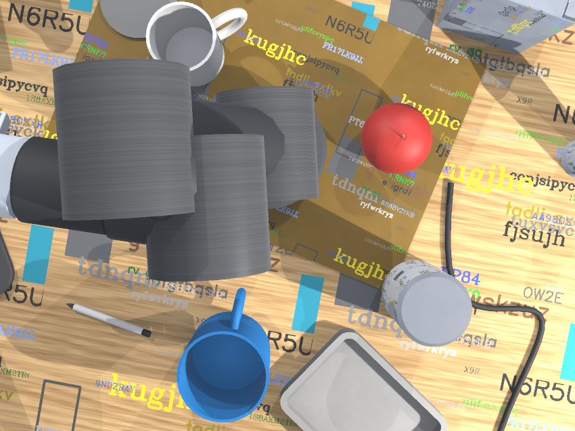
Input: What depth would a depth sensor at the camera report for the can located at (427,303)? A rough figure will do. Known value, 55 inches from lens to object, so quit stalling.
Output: 55 inches
